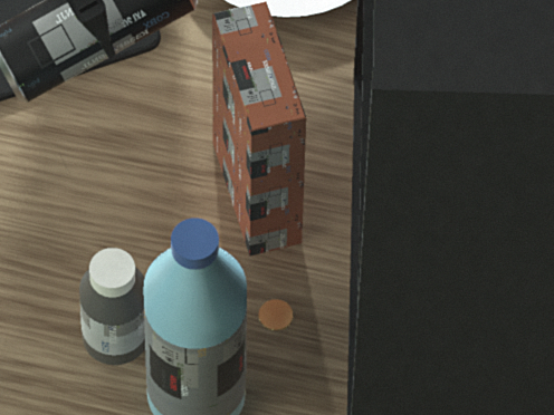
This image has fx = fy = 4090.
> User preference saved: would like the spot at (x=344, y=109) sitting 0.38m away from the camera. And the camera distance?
2.86m
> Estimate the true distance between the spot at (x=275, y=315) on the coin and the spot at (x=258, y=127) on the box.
0.18m
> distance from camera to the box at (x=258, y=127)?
2.66m
